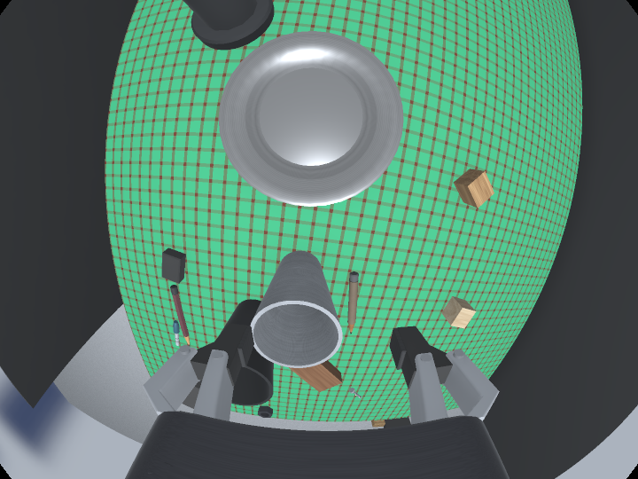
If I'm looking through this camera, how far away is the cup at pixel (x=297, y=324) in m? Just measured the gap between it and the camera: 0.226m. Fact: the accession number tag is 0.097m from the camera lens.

0.226m.

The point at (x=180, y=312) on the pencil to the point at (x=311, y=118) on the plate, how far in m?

0.292m.

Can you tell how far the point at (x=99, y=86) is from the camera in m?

0.334m.

